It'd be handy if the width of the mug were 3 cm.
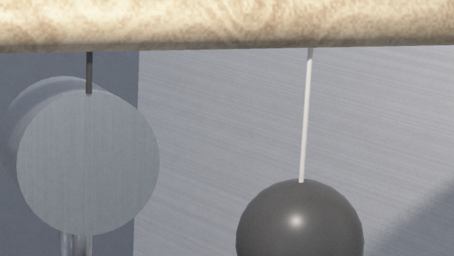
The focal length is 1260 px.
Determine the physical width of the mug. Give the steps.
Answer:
Distance from the camera ≈ 60.6 cm
Endpoints: (26, 201), (153, 132)
Apparent span = √((153 − 26)² + (201 − 132)²) = 145 px
Actual span = distance from the camera × apparent span / focal length = 60.6 × 145 / 1260 = 7.0 cm
